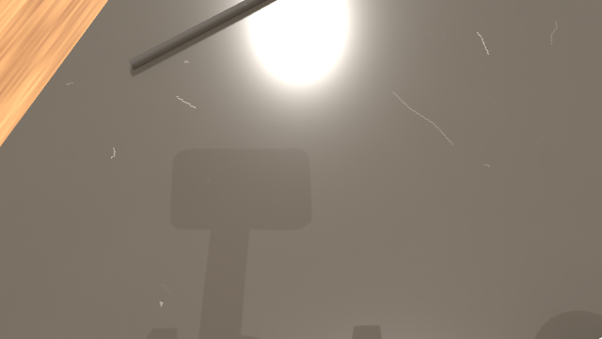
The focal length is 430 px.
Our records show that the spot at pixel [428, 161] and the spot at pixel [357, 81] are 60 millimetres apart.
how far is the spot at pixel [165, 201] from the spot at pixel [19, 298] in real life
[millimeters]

82

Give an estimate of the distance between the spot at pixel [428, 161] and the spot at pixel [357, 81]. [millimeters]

60

